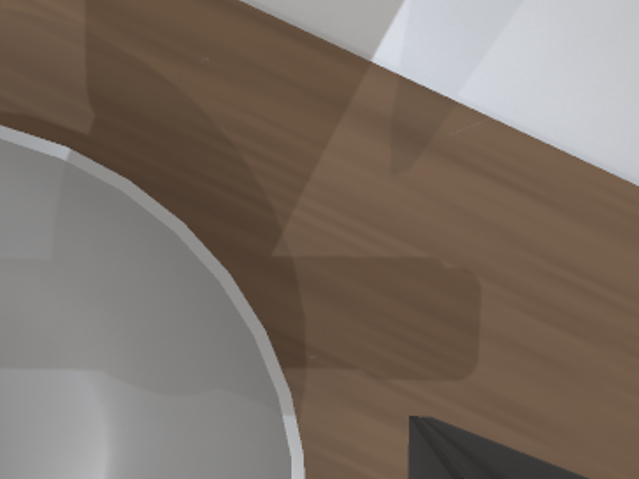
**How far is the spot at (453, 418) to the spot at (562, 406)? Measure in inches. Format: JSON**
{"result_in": 1.2}

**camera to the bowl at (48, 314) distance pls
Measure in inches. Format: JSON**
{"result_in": 9.1}

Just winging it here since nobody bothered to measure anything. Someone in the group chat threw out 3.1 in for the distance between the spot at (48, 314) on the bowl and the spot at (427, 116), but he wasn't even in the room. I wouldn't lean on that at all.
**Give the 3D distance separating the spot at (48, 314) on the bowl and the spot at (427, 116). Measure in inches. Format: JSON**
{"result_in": 4.5}

